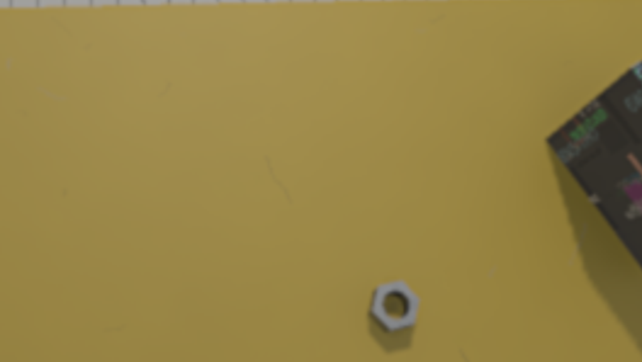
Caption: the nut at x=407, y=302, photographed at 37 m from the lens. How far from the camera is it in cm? About 36.7 centimeters, going by the photo. Is 37 m a typo?
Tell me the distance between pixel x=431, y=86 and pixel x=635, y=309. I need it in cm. 14.6 centimeters
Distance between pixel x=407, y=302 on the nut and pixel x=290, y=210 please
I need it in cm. 6.7 centimeters
